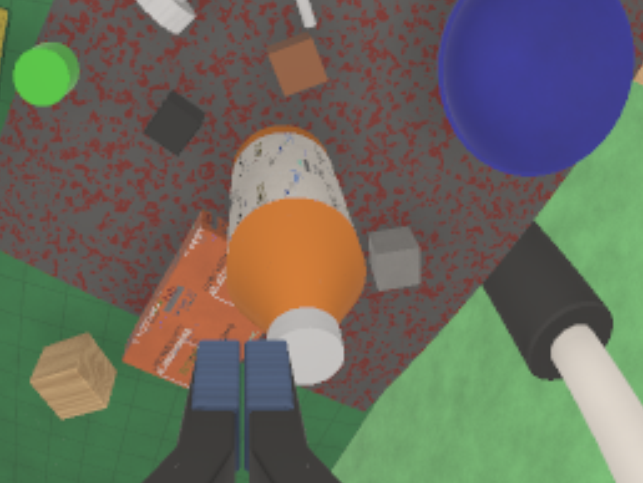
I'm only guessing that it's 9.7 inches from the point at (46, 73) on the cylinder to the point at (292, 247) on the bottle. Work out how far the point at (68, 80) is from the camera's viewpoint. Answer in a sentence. Seen from the camera, the point at (68, 80) lies at a depth of 11.9 inches.
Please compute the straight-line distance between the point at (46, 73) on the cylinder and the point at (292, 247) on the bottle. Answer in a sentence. Between the point at (46, 73) on the cylinder and the point at (292, 247) on the bottle, the distance is 7.6 inches.
